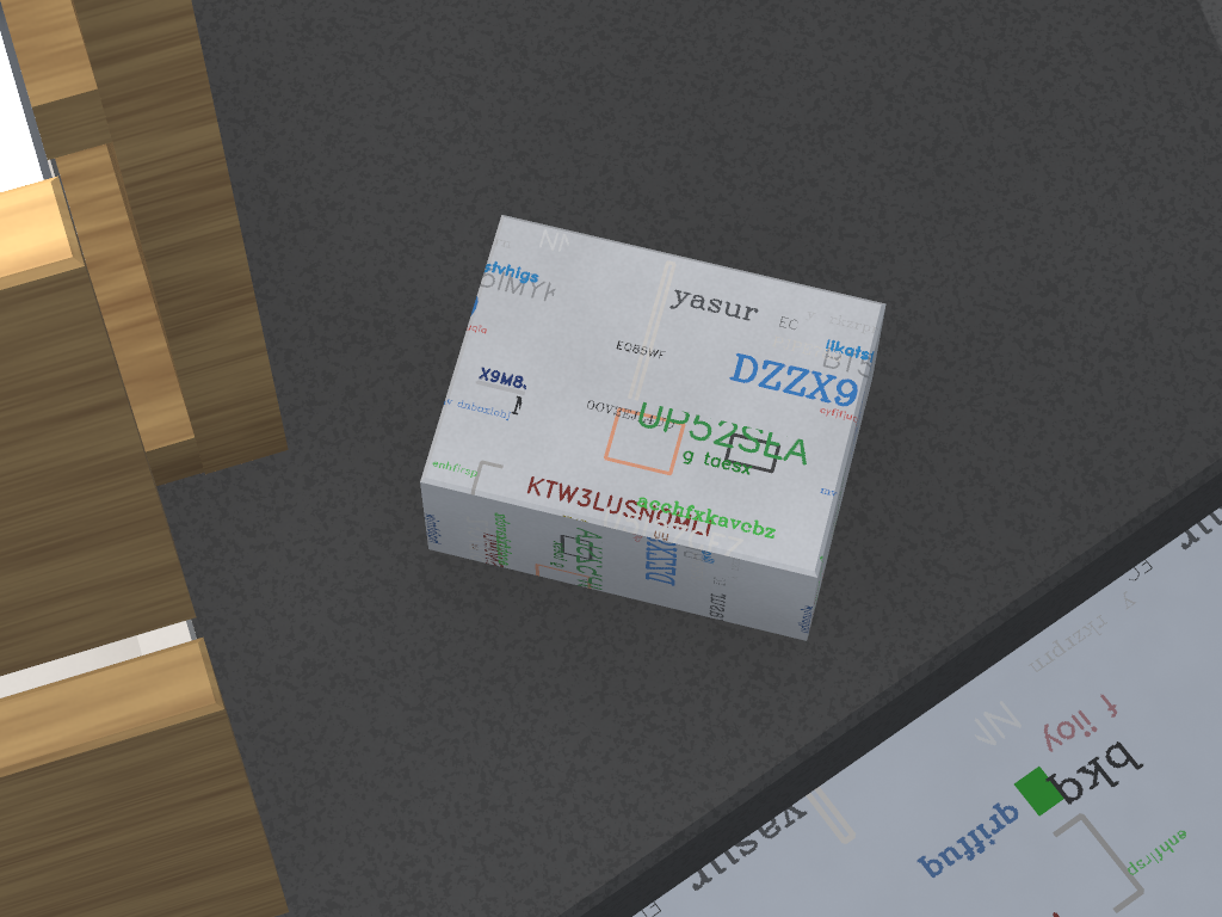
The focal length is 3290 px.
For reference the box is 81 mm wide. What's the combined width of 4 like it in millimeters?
324
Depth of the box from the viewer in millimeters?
654
